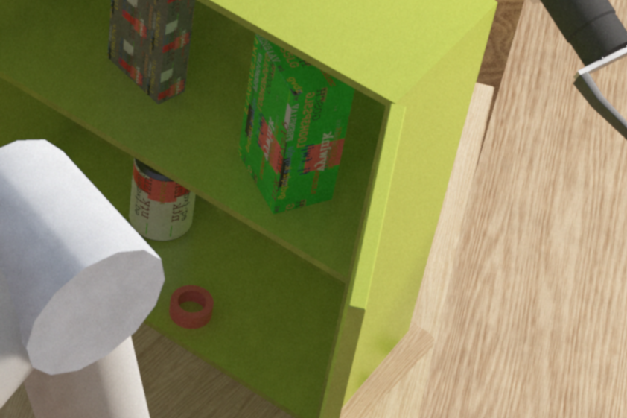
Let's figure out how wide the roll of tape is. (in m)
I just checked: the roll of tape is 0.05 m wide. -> No need to estimate: it's 0.05 m.
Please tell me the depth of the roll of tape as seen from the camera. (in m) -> The camera is 2.06 m from the roll of tape.
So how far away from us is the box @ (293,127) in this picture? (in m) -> It's 1.78 m away.
